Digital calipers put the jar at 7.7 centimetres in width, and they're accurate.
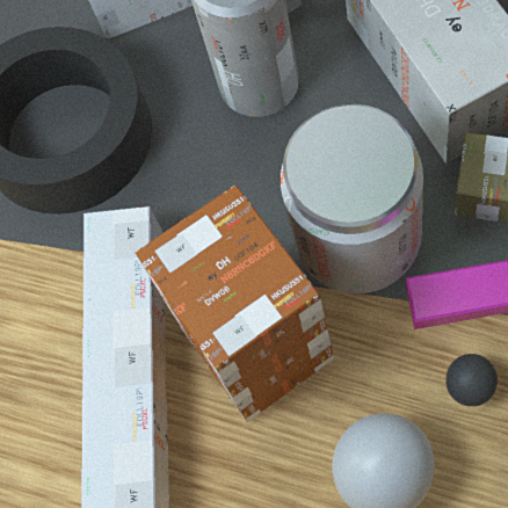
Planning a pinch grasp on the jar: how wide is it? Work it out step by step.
True span ~ 7.7 cm (given)
So the width is 7.7 cm.
